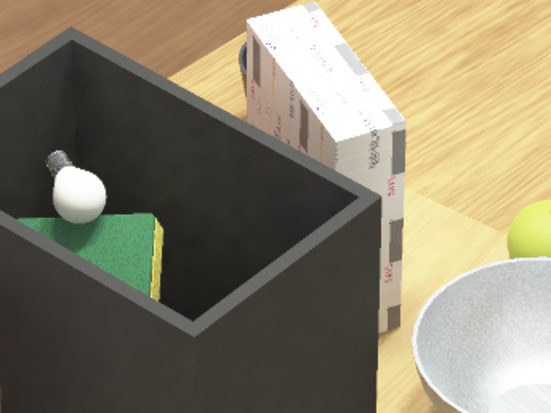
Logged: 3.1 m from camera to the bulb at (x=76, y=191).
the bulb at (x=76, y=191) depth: 3.1 m
